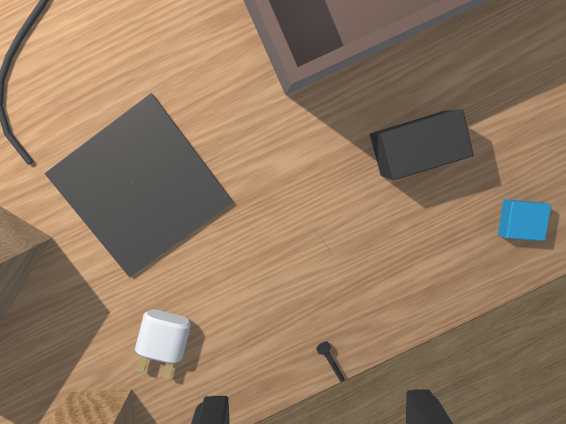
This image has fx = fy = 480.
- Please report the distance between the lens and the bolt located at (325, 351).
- 39.6 centimetres
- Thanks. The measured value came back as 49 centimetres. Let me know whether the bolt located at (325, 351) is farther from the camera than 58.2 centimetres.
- nope
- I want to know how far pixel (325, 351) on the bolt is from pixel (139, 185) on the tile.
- 25 centimetres
